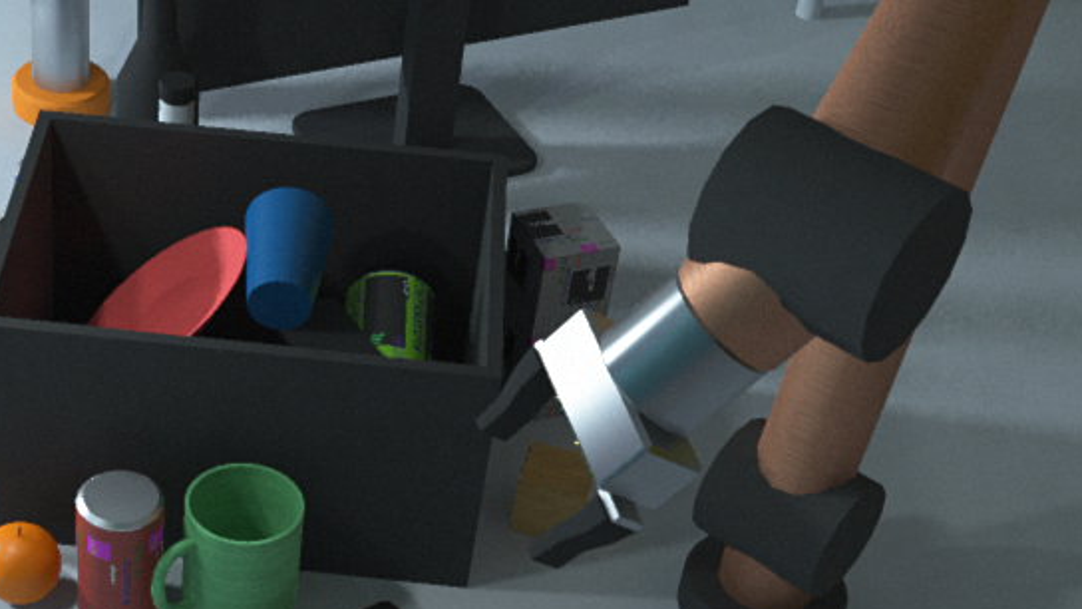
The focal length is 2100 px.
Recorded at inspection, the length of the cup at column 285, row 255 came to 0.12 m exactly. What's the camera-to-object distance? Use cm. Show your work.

True size ≈ 12.0 cm (from the question)
Edge pixels: (289, 188), (289, 327)
Apparent size = 327 - 188 = 139 px
Distance from the camera = focal length × true size / apparent size = 2100 × 12.0 / 139 = 181.3 cm
